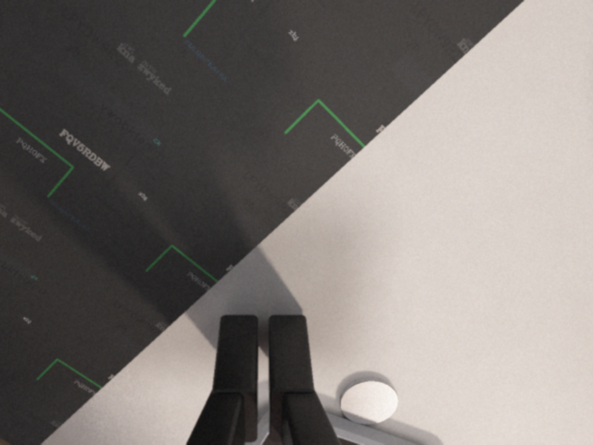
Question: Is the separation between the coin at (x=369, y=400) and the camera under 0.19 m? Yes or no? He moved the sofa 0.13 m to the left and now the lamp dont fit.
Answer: yes

